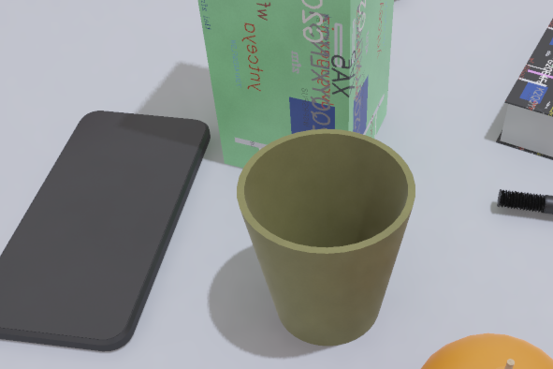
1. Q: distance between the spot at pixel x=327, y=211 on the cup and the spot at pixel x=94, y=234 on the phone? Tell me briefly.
About 12.1 centimetres, straight-line.
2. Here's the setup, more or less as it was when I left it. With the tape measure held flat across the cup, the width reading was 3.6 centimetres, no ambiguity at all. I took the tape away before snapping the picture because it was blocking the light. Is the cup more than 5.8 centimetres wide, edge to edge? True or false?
False
